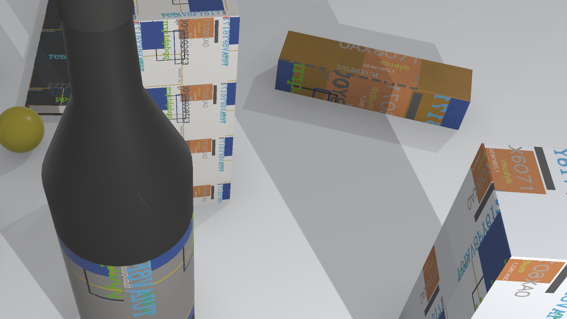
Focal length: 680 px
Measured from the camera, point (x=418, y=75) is 0.639 m away.
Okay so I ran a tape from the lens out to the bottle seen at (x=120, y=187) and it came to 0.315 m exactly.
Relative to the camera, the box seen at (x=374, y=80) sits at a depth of 0.63 m.
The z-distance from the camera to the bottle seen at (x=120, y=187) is 0.315 m.
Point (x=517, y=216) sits 0.334 m from the camera.
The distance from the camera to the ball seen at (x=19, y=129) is 0.557 m.
